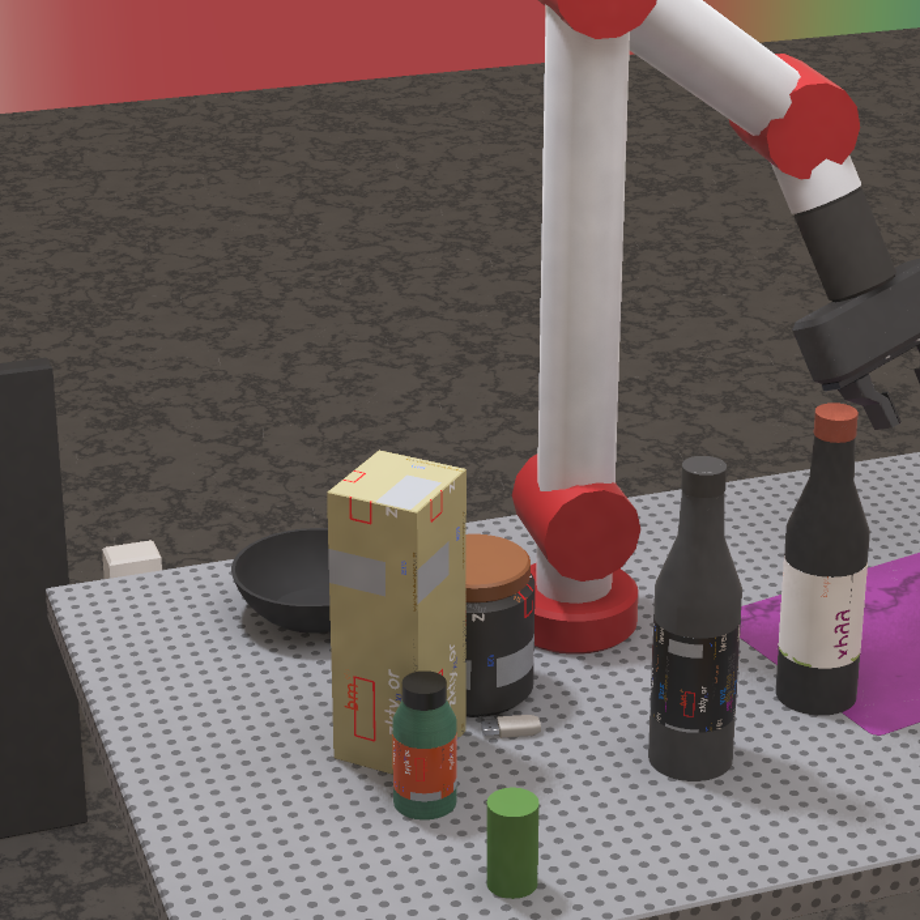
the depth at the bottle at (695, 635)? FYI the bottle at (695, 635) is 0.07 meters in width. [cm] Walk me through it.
Real size: about 7.0 cm (from the question)
Endpoints: (653, 616), (739, 620)
Apparent size = sqrt((739 - 653)^2 + (620 - 616)^2) = 86 px
Focal length: about 2370 px
Distance from the camera = focal length * real size / apparent size = 2370 * 7.0 / 86 = 192.9 cm
